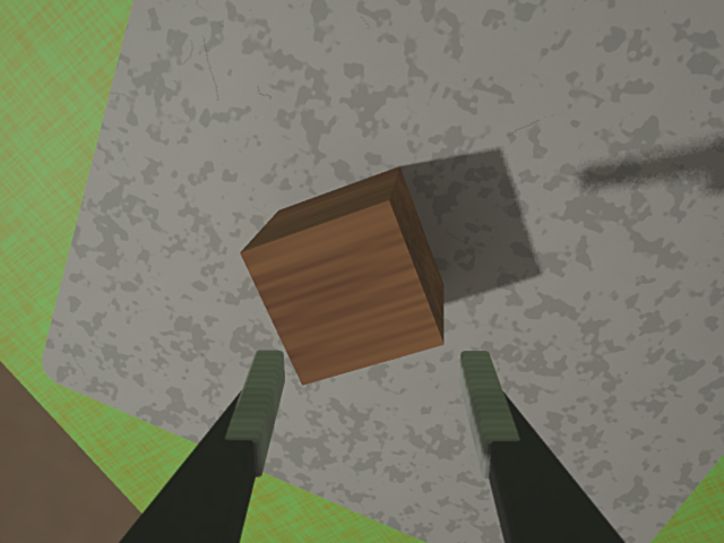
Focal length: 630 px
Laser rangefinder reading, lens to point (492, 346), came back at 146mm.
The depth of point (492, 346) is 146mm.
